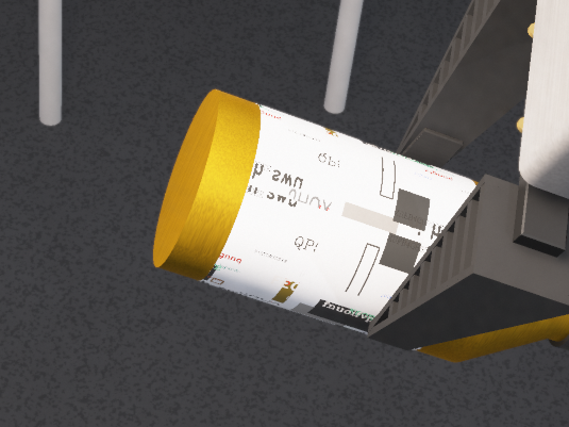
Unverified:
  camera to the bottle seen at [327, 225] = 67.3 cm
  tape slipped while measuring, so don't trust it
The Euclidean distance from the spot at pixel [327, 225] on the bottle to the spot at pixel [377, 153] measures 3.6 cm.
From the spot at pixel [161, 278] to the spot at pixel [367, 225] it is 143.7 cm.
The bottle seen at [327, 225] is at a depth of 53.5 cm.
